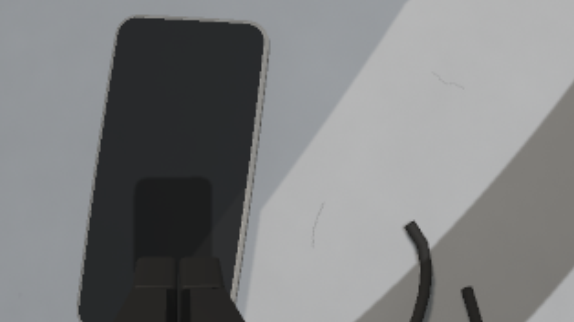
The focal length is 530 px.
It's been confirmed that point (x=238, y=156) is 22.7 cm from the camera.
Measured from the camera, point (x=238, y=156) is 22.7 cm away.
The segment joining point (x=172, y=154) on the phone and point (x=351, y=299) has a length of 10.2 cm.
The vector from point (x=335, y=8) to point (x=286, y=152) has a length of 7 cm.
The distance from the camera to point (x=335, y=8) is 23.7 cm.
